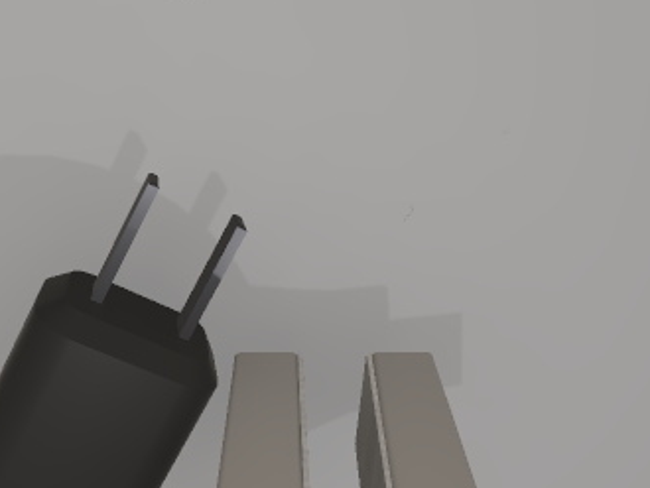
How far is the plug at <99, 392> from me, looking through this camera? 3.6 inches
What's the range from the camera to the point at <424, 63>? 4.4 inches
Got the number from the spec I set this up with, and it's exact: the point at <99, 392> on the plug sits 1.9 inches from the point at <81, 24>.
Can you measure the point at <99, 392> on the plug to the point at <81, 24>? 1.9 inches
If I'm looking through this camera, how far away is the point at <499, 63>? 4.4 inches
